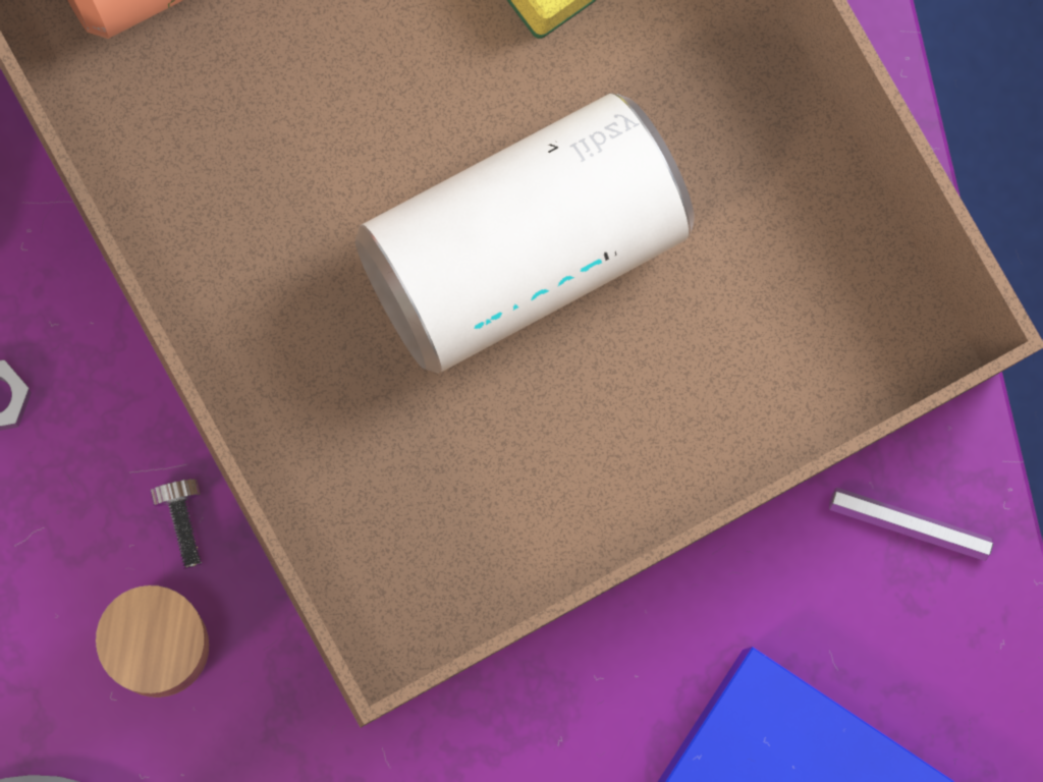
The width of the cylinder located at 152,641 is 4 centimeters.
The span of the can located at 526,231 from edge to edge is 6 centimeters.
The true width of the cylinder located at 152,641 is 4 centimeters.
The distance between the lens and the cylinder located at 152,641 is 99 centimeters.
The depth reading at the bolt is 104 centimeters.
